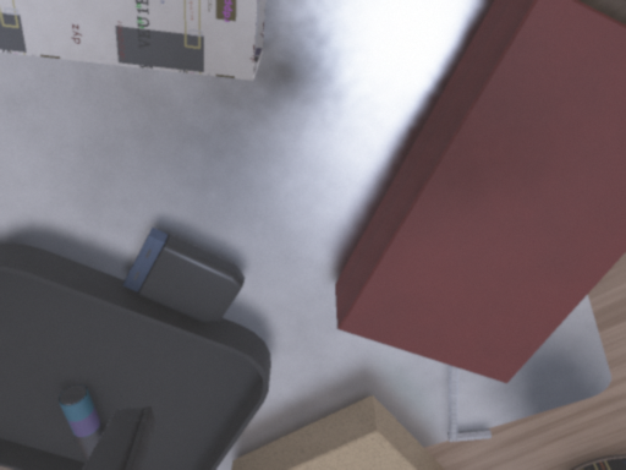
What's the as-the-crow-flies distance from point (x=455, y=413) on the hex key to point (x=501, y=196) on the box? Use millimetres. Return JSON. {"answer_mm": 151}
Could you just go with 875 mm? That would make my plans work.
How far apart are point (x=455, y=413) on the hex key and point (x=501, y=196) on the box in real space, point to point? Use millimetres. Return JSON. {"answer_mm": 151}
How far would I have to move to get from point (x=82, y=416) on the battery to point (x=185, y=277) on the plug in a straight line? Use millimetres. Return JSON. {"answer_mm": 107}
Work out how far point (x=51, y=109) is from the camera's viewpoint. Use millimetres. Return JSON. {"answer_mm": 198}
